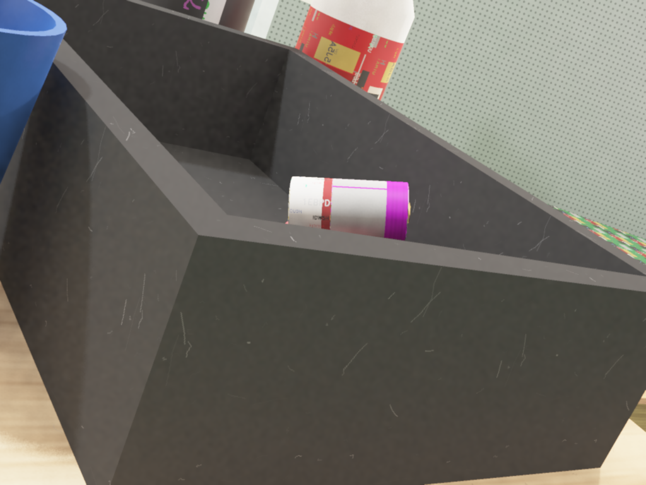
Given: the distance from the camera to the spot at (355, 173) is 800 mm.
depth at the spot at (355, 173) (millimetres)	800
